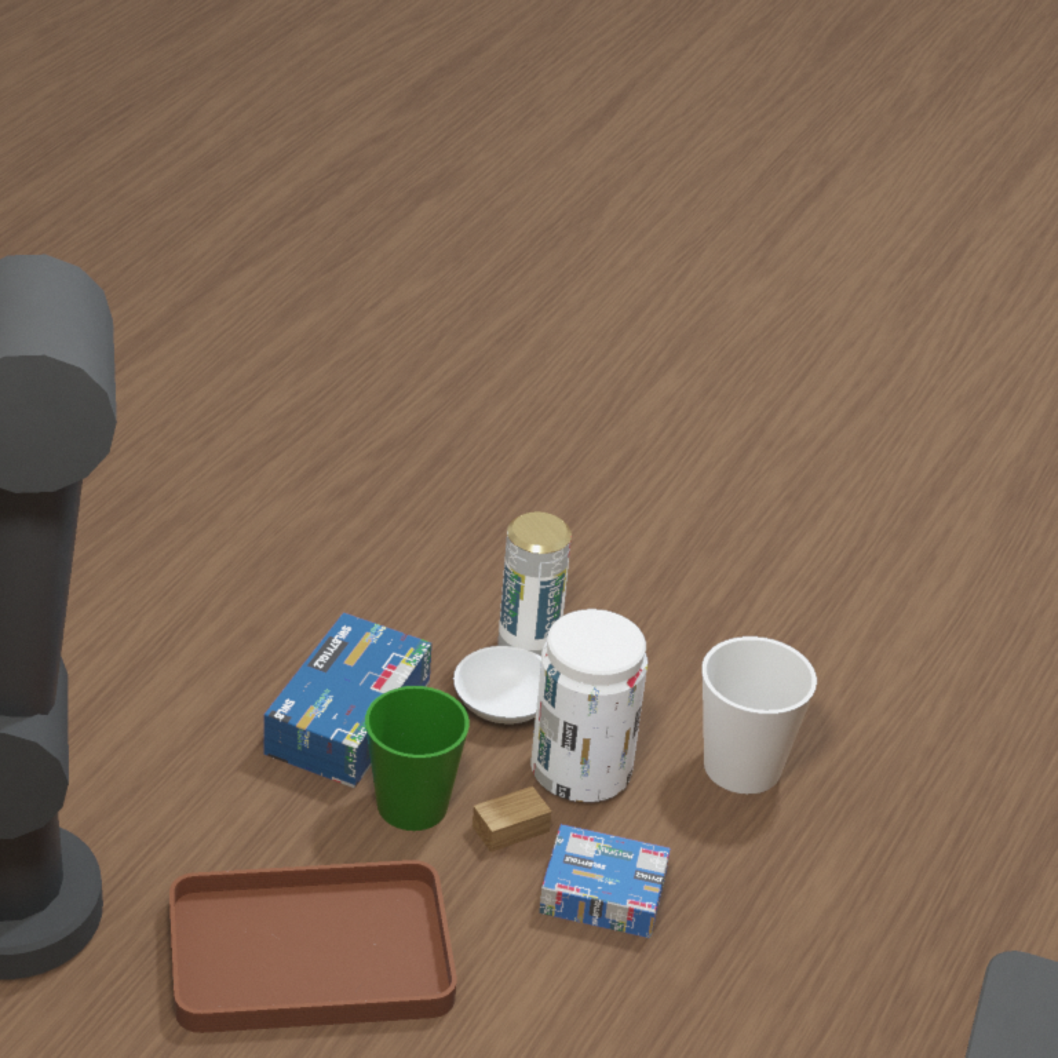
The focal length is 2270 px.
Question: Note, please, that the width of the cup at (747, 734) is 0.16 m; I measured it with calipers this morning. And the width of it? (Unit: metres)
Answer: 0.16

